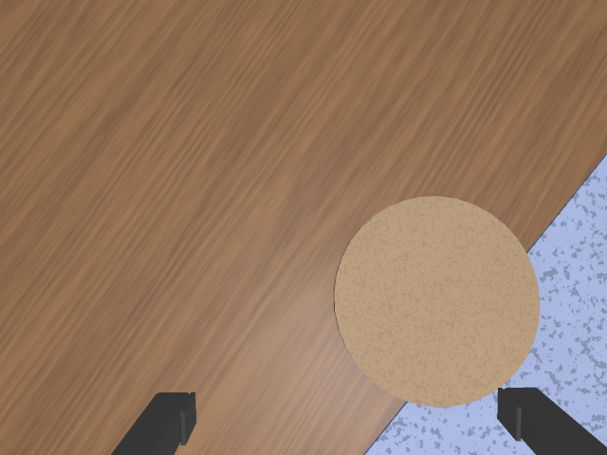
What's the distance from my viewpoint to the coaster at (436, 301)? 20.3 cm
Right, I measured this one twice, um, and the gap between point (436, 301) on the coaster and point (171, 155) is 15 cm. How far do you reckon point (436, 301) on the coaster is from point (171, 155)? 15 cm
